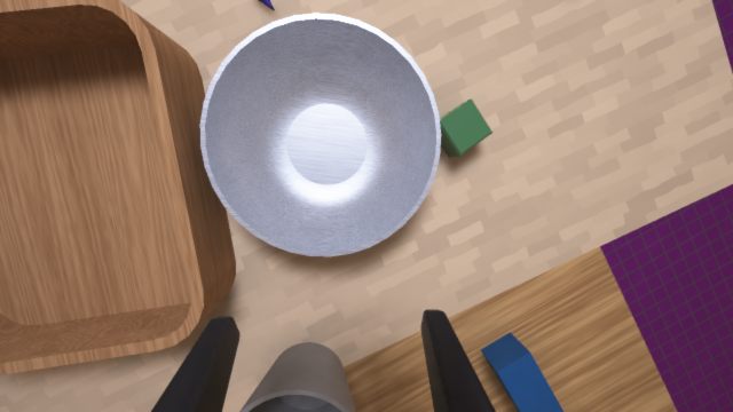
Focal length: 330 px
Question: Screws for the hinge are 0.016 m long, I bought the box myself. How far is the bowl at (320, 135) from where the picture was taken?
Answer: 0.246 m

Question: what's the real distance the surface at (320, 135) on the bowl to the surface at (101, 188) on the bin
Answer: 0.165 m

